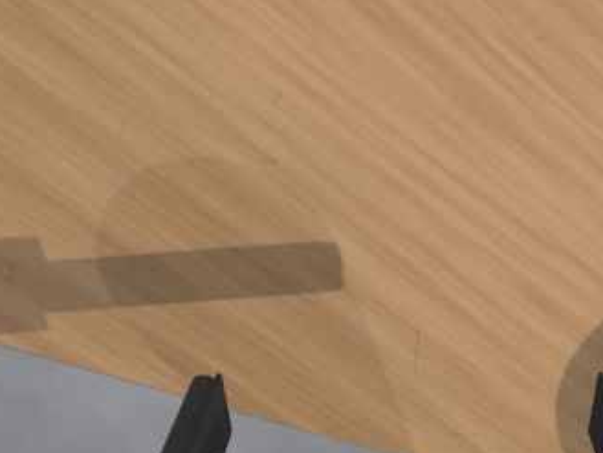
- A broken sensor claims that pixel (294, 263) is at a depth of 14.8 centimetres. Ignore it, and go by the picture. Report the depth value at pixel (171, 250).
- 18.9 centimetres from the camera.
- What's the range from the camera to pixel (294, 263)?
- 18.3 centimetres or so.
